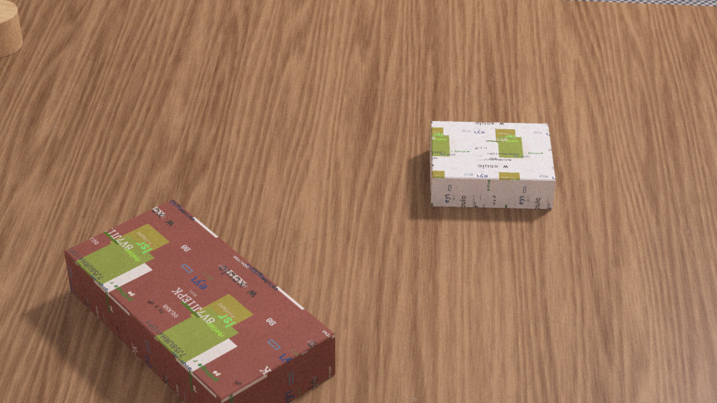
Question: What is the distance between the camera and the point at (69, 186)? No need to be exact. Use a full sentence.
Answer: The camera is separated from the point at (69, 186) by 104 cm.

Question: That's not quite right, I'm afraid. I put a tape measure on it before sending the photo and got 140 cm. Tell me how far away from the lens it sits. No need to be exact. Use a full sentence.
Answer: The camera is separated from the point at (69, 186) by 140 cm.

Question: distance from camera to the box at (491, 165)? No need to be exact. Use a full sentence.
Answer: In camera coordinates, the box at (491, 165) has a depth of 137 cm.

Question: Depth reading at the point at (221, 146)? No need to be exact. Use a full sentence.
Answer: The point at (221, 146) is at a depth of 146 cm.

